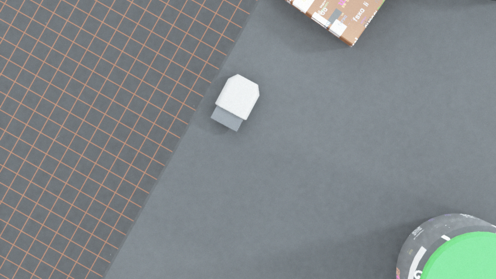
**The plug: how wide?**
2.5 centimeters

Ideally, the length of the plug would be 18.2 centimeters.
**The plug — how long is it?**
3.7 centimeters

